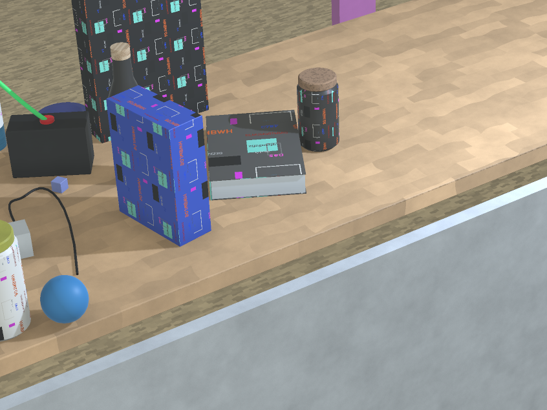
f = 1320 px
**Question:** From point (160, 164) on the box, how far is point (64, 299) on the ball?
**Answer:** 0.9 feet

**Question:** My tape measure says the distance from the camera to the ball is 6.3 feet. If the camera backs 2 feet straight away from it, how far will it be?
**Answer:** 8.3 feet

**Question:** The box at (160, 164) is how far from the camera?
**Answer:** 6.8 feet

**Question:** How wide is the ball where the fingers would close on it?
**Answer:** 0.2 feet

